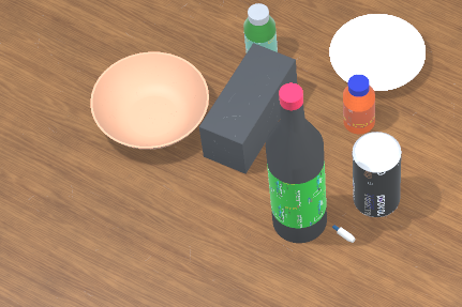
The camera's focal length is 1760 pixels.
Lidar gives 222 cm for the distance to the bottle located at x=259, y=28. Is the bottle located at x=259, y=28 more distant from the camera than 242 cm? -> no
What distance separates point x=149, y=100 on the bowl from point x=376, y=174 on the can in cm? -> approx. 35 cm
